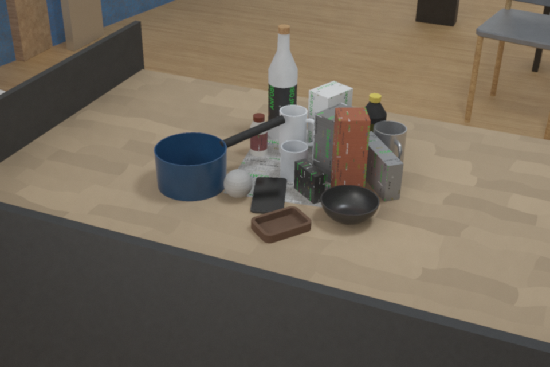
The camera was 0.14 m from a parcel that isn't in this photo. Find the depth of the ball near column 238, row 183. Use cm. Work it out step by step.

True span ≈ 6.4 cm
Edge pixels: (224, 183), (252, 183)
Apparent span = 252 - 224 = 28 px
Focal length ≈ 750 px
Distance = focal length * true span / apparent span = 750 * 6.4 / 28 = 171.4 cm
